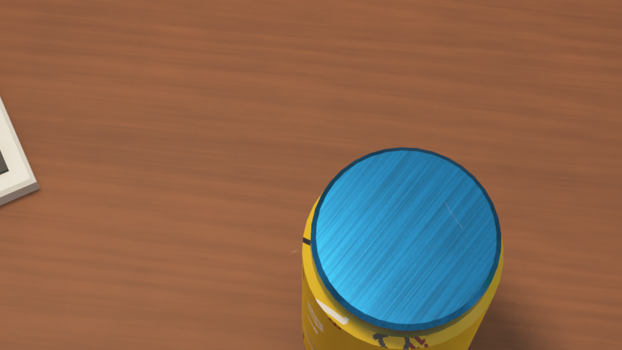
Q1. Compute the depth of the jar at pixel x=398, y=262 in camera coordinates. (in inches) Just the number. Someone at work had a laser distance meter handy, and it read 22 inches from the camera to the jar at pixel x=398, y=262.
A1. 22

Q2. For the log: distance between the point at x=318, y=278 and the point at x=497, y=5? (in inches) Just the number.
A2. 9.6

